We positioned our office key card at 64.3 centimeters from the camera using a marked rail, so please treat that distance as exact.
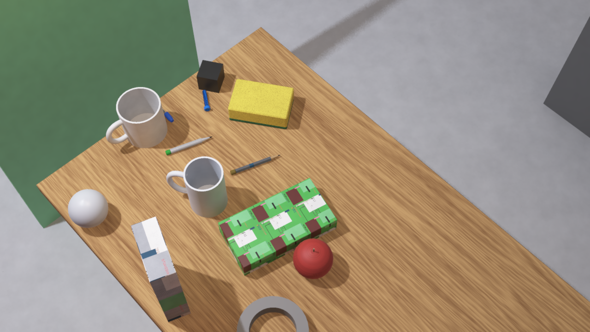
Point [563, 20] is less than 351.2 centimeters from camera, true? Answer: Yes.
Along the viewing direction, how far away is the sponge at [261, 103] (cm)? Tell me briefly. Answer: 133 centimeters from the camera.
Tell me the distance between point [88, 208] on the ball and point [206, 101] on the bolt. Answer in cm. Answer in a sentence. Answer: My estimate is 31.6 centimeters.
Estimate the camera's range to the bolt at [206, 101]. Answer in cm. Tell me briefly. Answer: Around 136.7 centimeters.
